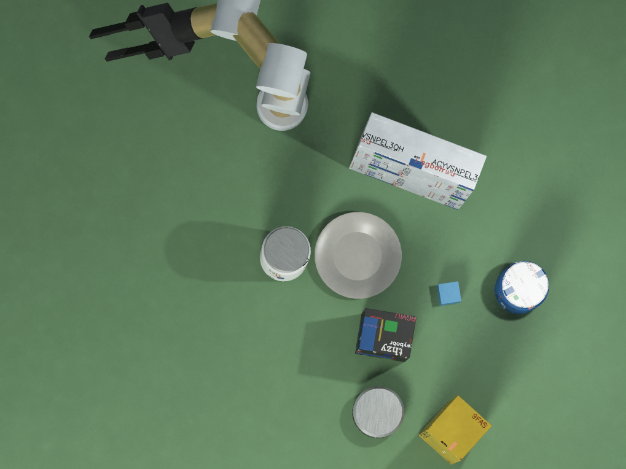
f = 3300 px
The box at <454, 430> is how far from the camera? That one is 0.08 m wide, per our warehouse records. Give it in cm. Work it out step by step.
Physical span: about 8.0 cm (given)
Opposite edges: (436, 413), (473, 446)
Span in the image = sqrt((473 - 436)^2 + (446 - 413)^2) = 50 px
Depth = focal length * physical span / span in the image = 3300 * 8.0 / 50 = 528.0 cm
